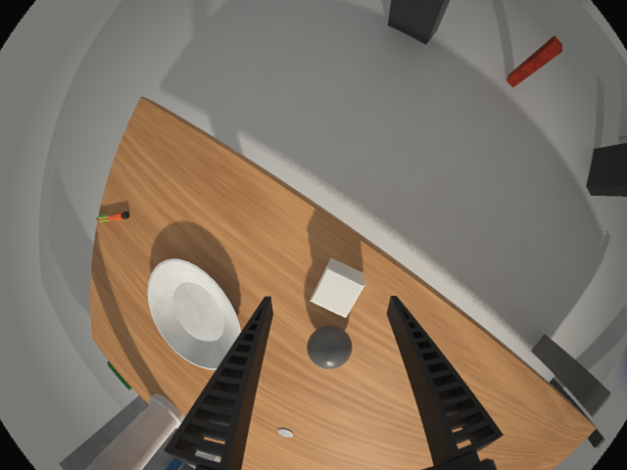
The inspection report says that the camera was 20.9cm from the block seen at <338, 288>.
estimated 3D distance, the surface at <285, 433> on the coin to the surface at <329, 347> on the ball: 27.6cm.
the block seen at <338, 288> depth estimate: 20.9cm.
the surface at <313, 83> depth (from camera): 115.1cm.
